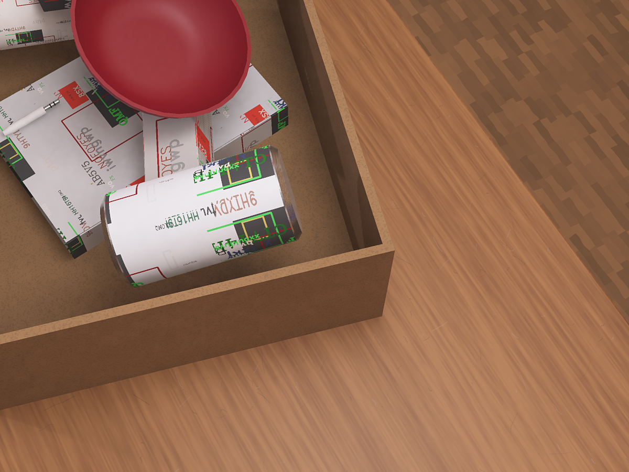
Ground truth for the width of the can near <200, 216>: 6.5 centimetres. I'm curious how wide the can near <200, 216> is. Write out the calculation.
Physical size = 6.5 cm (as stated)
There's nothing to calculate: the width is 6.5 cm.
